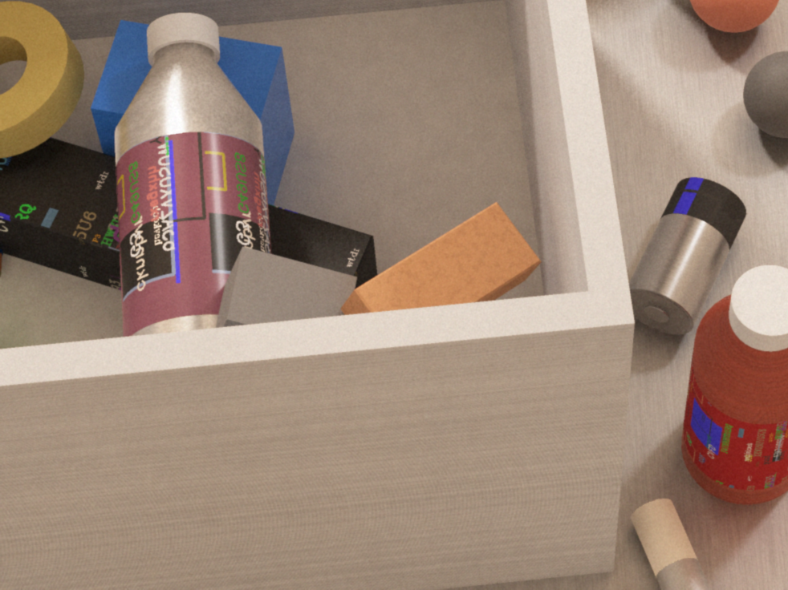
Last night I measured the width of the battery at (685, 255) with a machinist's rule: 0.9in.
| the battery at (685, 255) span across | 0.9in. |
